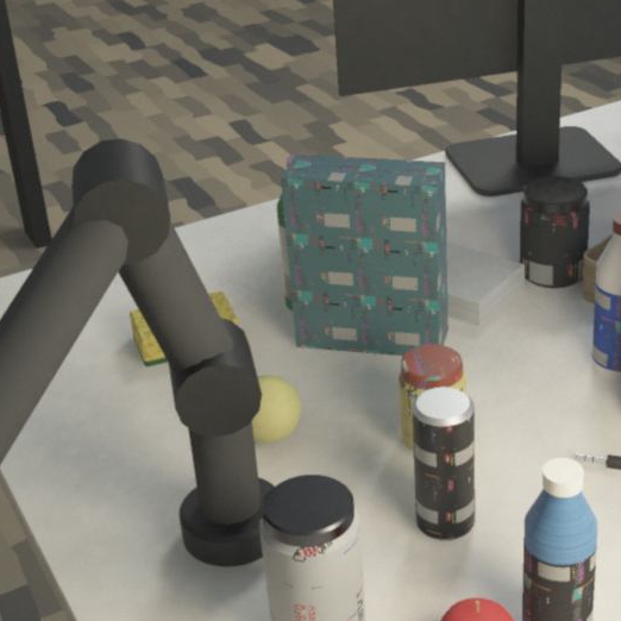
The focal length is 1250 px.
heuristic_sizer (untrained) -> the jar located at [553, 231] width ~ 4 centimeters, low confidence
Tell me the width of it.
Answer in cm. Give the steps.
Distance from the camera ≈ 144.7 cm
Edge pixels: (520, 231), (588, 231)
Apparent size = 588 − 520 = 68 px
Actual size = distance from the camera × apparent size ÷ focal length = 144.7 × 68 ÷ 1250 = 7.9 cm
